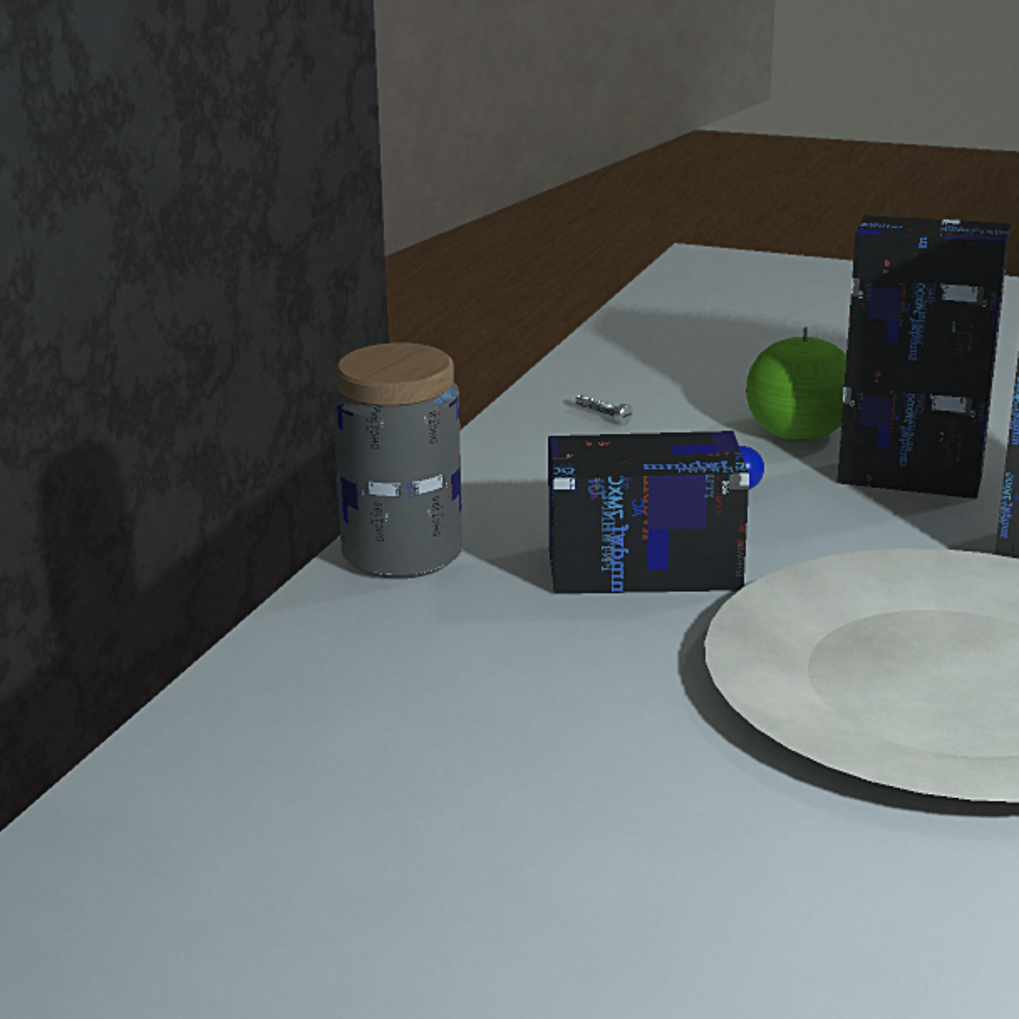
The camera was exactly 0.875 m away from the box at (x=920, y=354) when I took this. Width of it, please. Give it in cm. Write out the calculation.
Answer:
Distance = 87.5 cm (from the question)
Opposite edges: (848, 345), (994, 361)
Size in pixels = √((994 − 848)² + (361 − 345)²) = 147 px
Focal length ≈ 1800 px
Actual size = distance × size in pixels ÷ focal length = 87.5 × 147 ÷ 1800 = 7.1 cm
